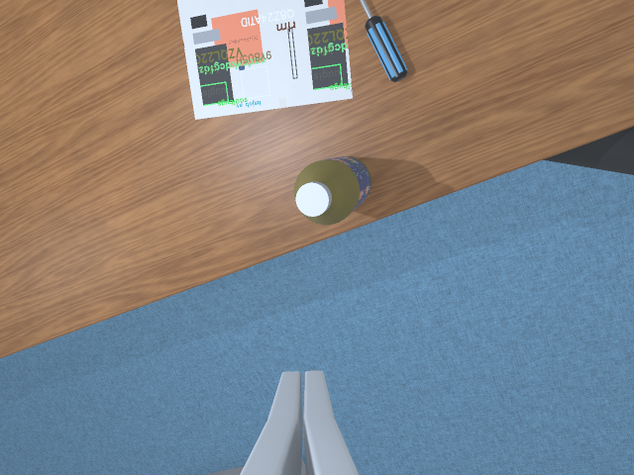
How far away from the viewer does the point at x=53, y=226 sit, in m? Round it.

0.67 m

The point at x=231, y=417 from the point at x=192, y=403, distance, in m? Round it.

0.16 m

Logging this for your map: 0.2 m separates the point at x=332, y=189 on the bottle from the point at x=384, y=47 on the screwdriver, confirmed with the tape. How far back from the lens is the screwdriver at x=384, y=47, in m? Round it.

0.5 m

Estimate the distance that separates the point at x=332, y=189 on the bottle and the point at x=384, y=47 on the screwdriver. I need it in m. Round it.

0.2 m

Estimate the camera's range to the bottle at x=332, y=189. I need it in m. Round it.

0.41 m

